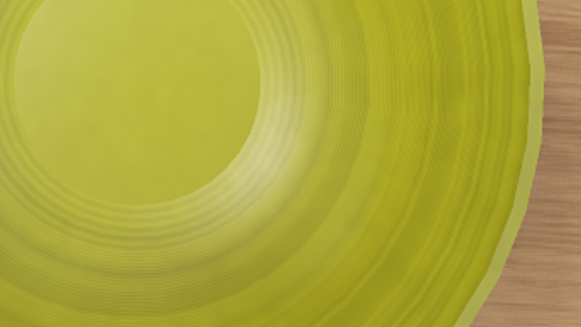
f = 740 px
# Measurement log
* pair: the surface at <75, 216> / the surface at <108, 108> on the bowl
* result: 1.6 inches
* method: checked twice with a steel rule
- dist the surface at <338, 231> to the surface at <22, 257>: 4.3 inches
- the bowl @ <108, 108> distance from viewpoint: 10.1 inches
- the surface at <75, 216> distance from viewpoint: 10.3 inches
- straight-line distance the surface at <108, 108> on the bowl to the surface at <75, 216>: 1.6 inches
